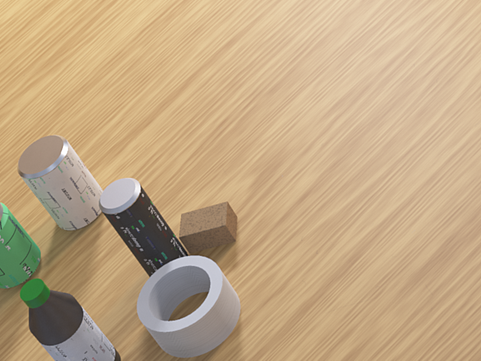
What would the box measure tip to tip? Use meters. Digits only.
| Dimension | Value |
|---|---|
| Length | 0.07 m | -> 0.07
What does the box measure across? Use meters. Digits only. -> 0.05
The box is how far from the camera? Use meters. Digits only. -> 1.47
